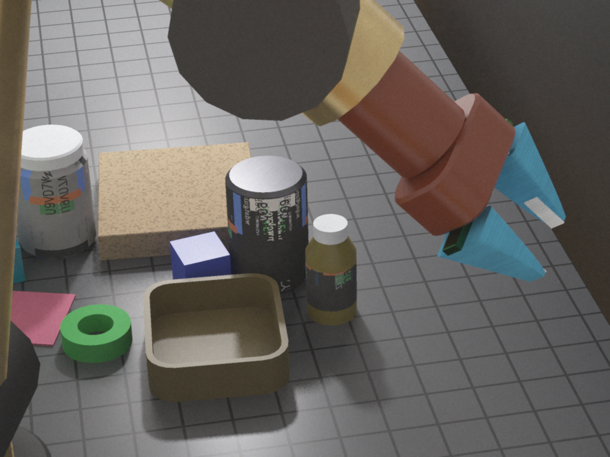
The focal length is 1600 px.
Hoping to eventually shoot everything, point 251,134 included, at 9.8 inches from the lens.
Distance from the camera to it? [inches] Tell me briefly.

Estimated at 68.3 inches.

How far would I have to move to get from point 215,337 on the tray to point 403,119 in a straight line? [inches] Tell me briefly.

Around 19.7 inches, point to point.

